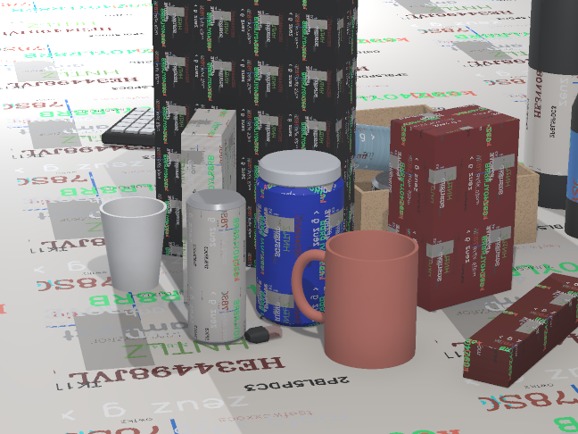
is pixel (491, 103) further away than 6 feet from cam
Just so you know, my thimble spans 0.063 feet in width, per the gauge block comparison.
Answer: Yes
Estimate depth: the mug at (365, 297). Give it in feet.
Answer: 4.8 feet.
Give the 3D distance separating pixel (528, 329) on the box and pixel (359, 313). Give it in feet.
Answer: They're about 0.5 feet apart.
